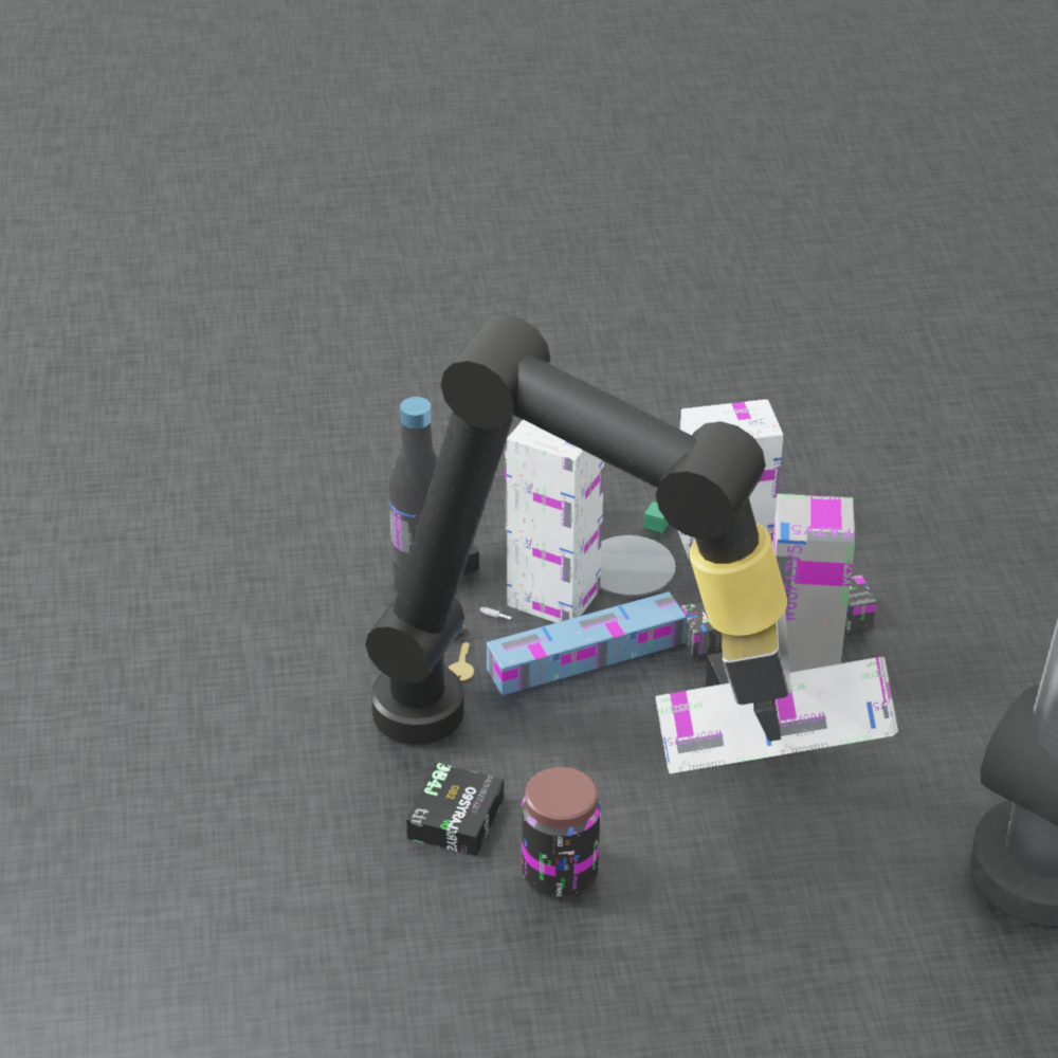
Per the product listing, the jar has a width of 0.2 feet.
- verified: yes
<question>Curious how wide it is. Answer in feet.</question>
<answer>0.2</answer>
